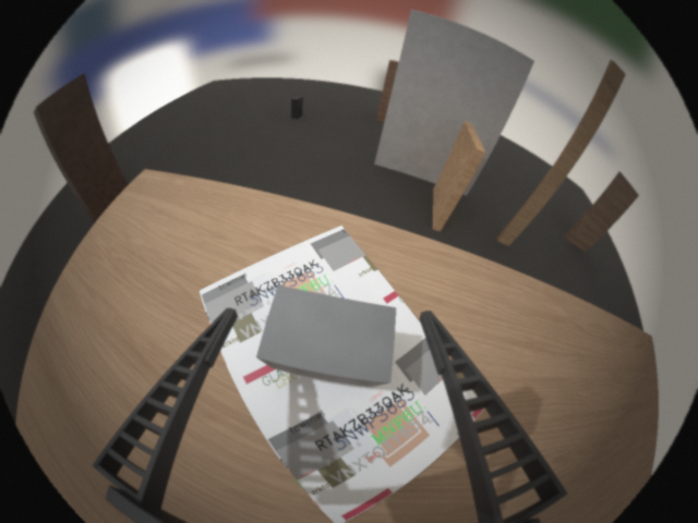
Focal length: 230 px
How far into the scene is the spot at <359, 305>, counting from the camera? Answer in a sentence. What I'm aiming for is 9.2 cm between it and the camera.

The camera is separated from the spot at <359, 305> by 11.8 cm.

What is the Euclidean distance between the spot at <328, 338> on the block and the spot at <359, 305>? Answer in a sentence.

The vector from the spot at <328, 338> on the block to the spot at <359, 305> has a length of 2.4 cm.

